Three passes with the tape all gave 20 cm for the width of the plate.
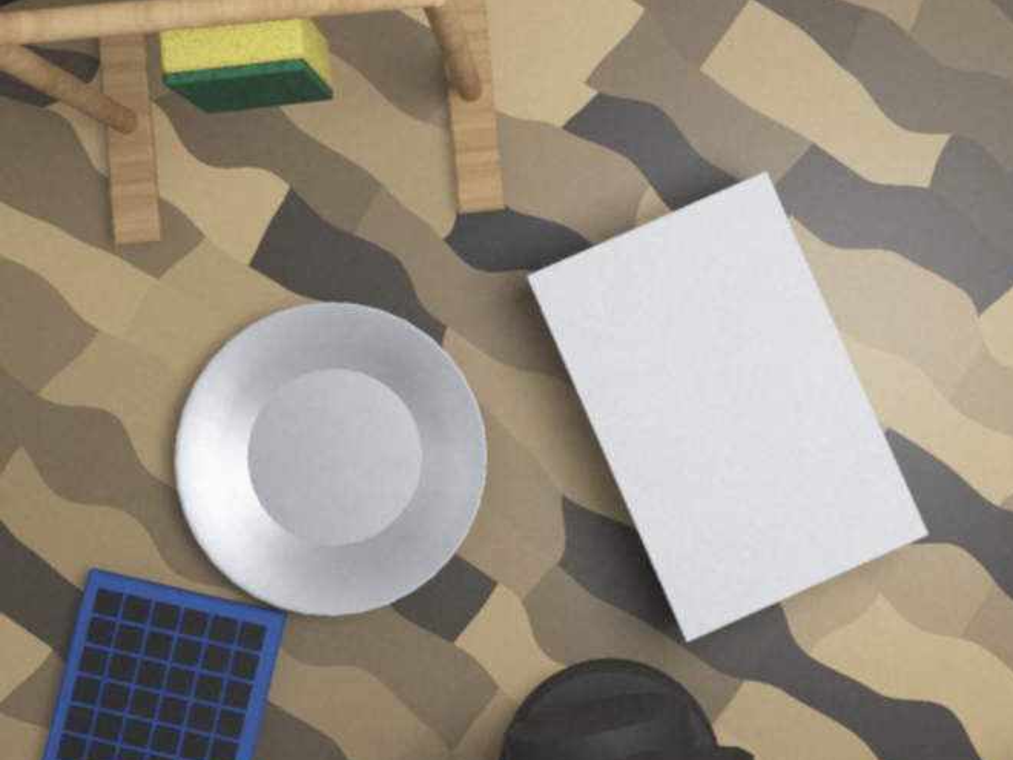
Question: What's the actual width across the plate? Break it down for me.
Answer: Real size = 20.0 cm (as stated)
There's nothing to calculate: the width is 20.0 cm.
